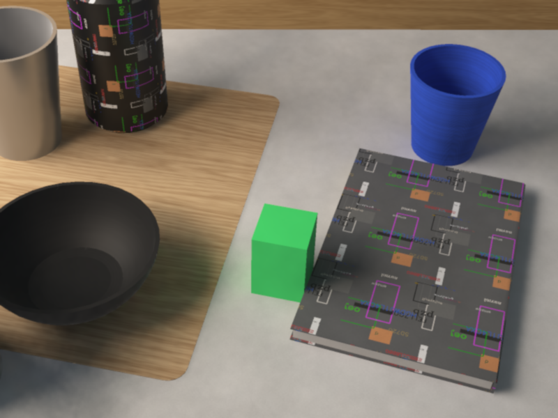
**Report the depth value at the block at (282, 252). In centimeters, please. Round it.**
56 centimeters

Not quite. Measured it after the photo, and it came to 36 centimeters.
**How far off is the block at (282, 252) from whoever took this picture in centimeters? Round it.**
36 centimeters

